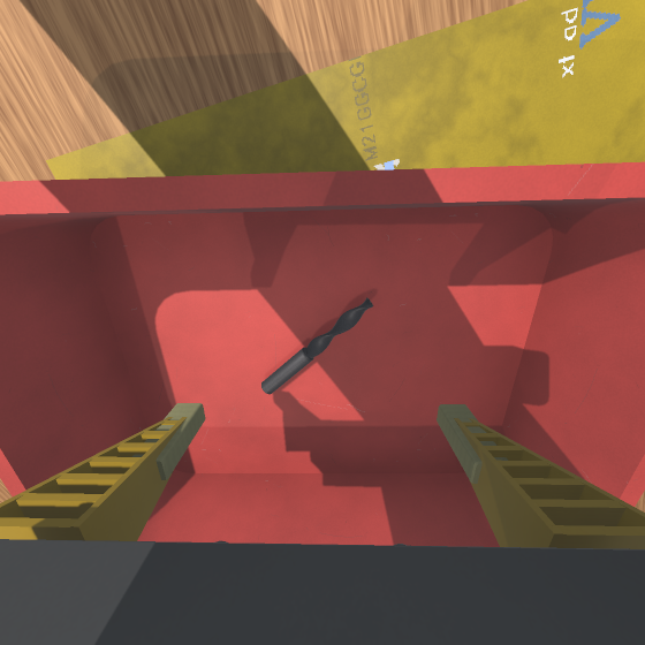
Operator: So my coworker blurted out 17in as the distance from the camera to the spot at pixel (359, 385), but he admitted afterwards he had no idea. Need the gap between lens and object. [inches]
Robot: 6.9in
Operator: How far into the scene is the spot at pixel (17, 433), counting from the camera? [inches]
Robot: 4.4in
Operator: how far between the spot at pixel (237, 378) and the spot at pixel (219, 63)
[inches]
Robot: 6.3in
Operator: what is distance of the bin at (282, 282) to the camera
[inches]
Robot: 5.9in
